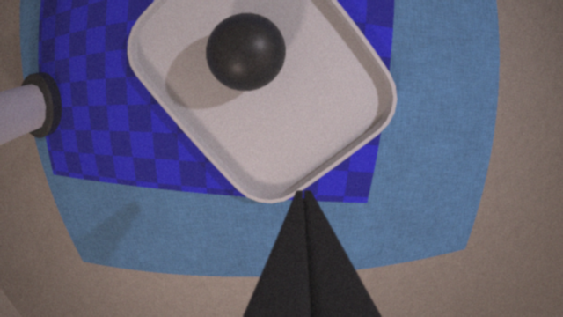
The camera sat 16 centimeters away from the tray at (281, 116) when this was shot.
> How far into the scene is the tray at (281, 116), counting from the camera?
16 centimeters
